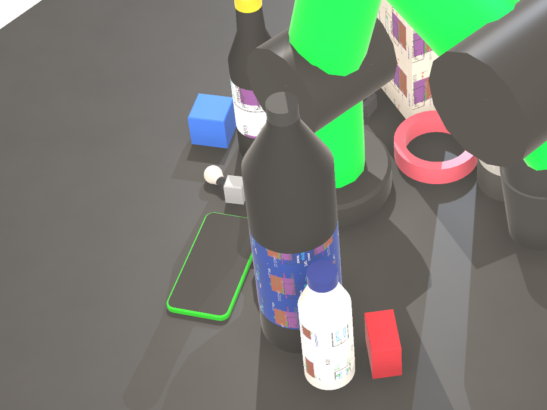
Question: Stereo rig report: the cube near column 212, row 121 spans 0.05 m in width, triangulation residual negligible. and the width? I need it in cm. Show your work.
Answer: Physical size = 5.0 cm (from the question)
No estimate is needed, so the answer is 5.0 cm.
